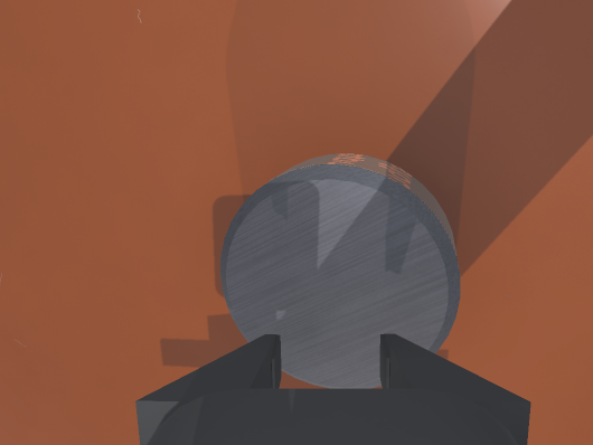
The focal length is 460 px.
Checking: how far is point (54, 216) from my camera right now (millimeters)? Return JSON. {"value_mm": 221}
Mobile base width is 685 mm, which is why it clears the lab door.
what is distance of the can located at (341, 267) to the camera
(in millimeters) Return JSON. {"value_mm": 152}
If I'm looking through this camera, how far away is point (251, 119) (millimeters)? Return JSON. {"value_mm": 183}
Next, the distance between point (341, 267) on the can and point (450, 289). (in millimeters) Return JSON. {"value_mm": 36}
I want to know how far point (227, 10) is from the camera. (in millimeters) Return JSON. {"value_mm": 174}
